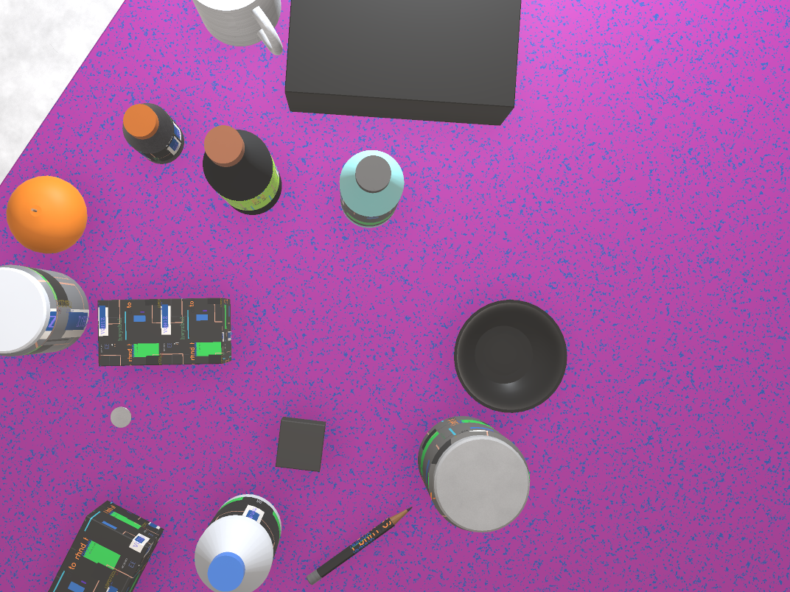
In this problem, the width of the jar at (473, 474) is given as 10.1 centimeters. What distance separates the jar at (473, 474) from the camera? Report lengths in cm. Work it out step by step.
True size ≈ 10.1 cm (from the question)
Edge pixels: (437, 509), (507, 439)
Apparent size = √((507 - 437)² + (509 - 439)²) = 99 px
Focal length ≈ 970 px
Depth = focal length · true size / apparent size = 970 · 10.1 / 99 = 99.0 cm
